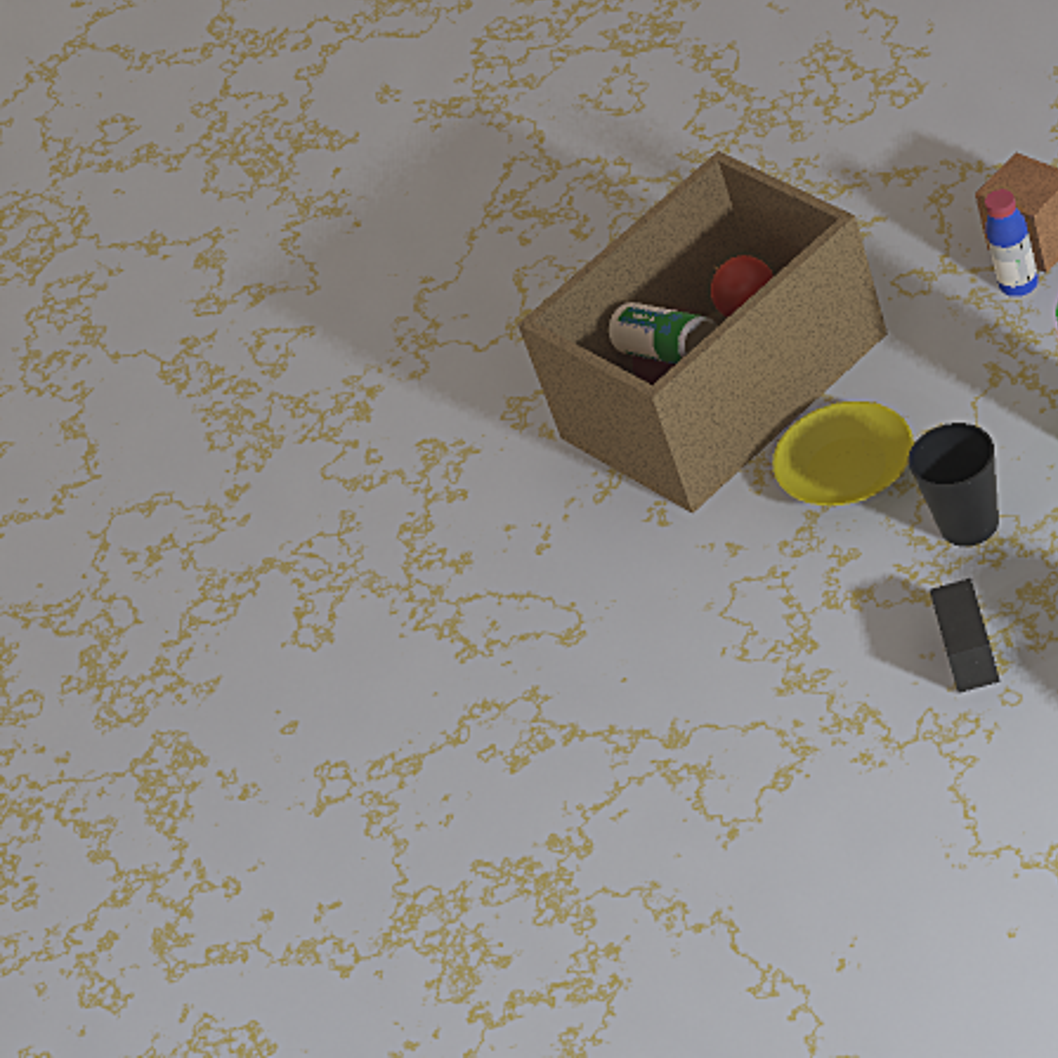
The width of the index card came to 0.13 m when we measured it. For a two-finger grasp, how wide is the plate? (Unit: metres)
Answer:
About 0.14 m.
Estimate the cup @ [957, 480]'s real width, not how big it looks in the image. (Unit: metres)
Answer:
About 0.08 m.
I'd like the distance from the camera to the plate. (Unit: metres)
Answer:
About 3.43 m.
